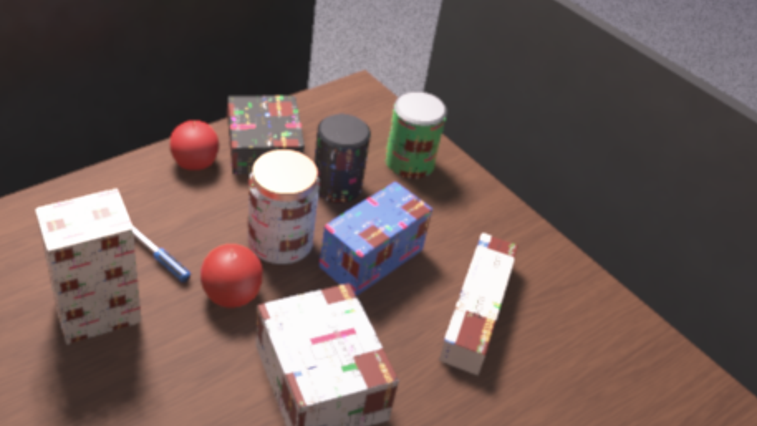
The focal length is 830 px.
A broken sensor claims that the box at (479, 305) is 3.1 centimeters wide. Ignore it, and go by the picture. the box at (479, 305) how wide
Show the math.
Distance from the camera ~ 99.9 cm
Endpoints: (460, 297), (498, 310)
Apparent span = sqrt((498 - 460)**2 + (310 - 297)**2) = 40 px
True span = distance from the camera * apparent span / focal length = 99.9 * 40 / 830 = 4.8 cm
